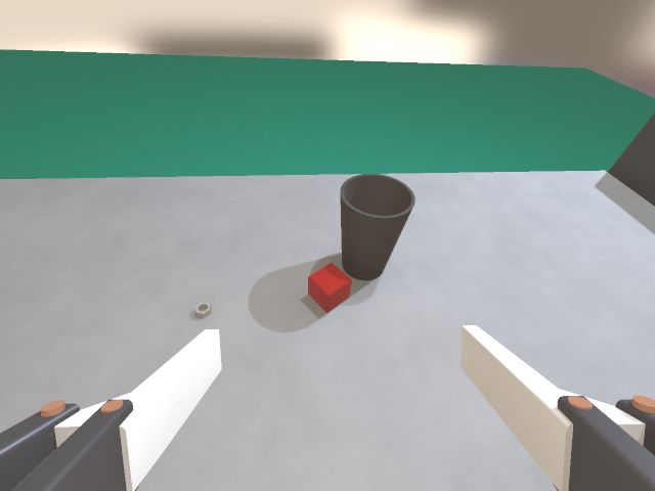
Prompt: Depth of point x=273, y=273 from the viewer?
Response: 347 mm.

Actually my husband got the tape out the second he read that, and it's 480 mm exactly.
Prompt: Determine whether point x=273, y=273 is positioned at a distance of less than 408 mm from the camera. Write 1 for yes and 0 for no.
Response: 0

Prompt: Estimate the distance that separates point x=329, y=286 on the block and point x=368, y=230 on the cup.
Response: 92 mm.

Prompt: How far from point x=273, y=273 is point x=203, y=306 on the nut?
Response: 110 mm.

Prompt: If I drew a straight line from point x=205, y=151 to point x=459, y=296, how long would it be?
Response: 3265 mm.

